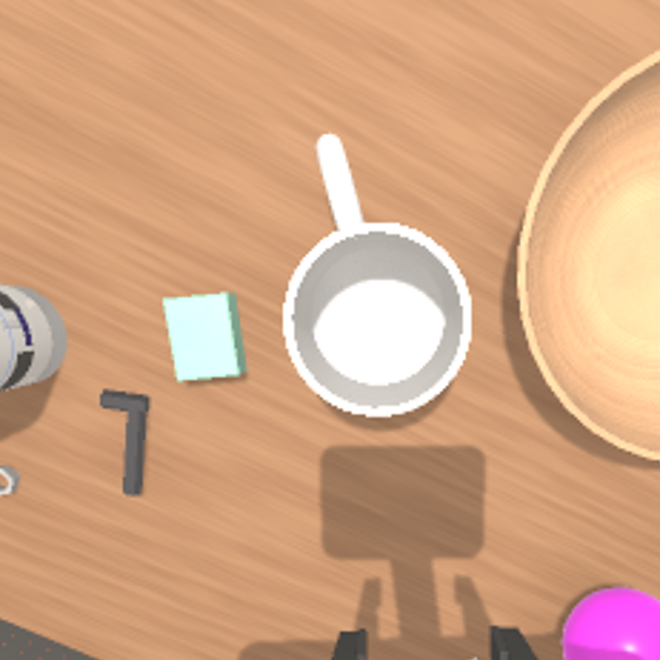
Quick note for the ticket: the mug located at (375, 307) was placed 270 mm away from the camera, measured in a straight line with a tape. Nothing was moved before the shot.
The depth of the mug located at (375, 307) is 270 mm.
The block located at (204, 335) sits 261 mm from the camera.
